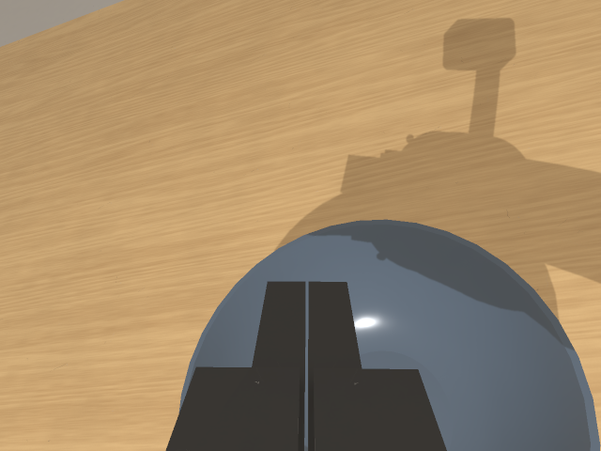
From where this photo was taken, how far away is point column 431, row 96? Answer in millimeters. About 361 mm from the camera.
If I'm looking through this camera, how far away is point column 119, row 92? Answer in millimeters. That's 524 mm.
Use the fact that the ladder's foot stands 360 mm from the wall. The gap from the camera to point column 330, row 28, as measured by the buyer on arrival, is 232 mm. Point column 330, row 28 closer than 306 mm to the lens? yes
